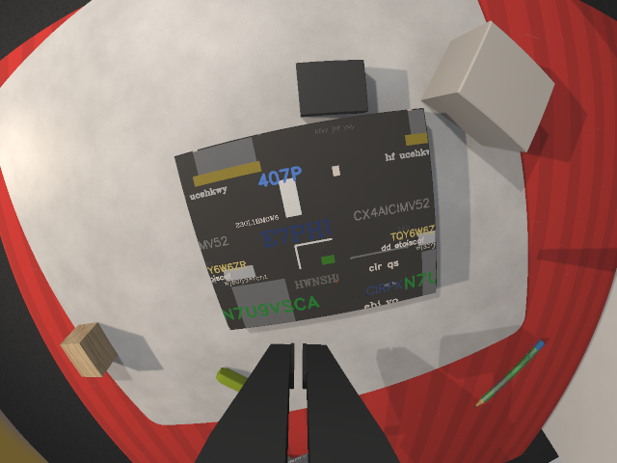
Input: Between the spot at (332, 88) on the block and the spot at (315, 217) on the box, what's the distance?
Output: 83 millimetres.
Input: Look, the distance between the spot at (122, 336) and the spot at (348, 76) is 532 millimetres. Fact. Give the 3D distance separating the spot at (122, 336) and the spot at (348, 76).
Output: 532 millimetres.
